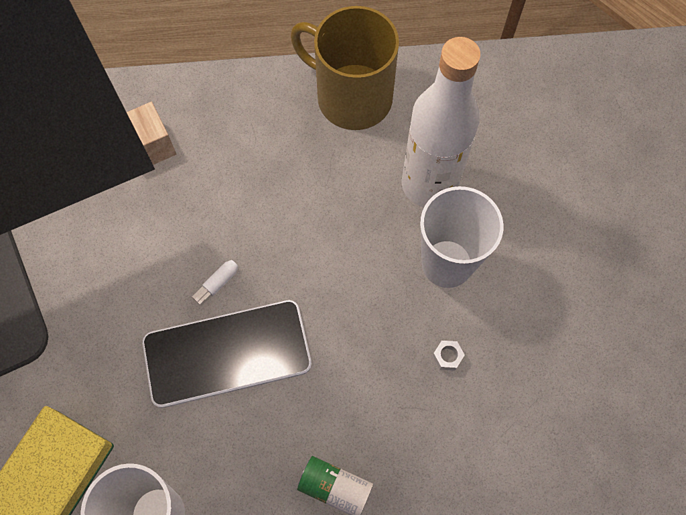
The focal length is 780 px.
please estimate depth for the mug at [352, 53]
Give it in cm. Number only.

84.3

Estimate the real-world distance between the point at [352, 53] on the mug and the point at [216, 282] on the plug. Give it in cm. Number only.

29.1

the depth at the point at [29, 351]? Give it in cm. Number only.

74.8

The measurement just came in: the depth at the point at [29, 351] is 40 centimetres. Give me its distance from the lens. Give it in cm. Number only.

40

